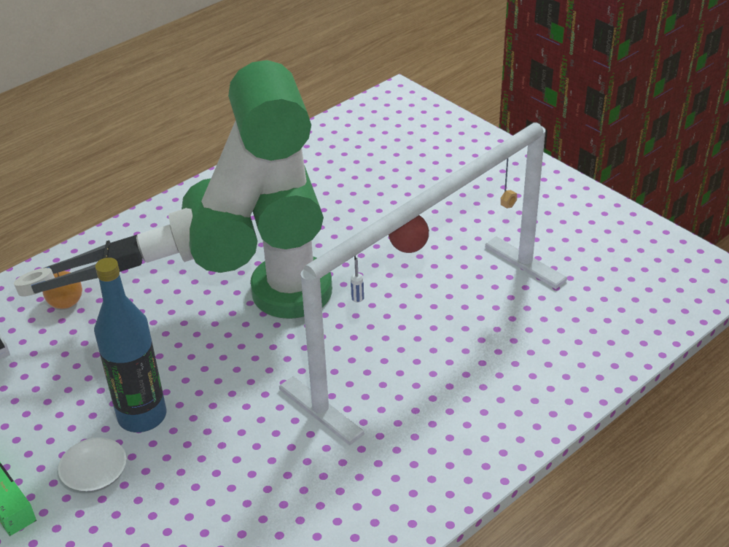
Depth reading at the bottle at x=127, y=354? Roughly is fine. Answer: 1.6 metres.
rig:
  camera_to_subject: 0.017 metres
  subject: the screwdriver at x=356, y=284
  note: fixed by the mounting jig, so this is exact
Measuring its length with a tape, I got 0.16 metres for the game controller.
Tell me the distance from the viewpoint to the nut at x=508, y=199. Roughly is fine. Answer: 1.8 metres.
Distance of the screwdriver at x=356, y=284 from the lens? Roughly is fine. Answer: It looks closer to 1.6 metres, so I'd double-check that 0.017 metres.
